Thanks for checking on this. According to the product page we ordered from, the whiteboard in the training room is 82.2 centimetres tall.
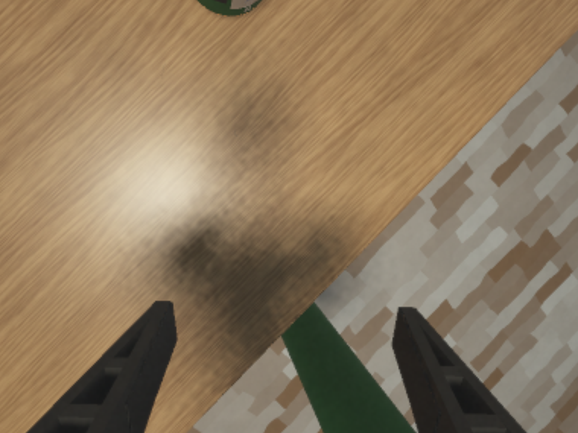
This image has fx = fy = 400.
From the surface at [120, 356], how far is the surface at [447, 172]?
About 109.7 centimetres

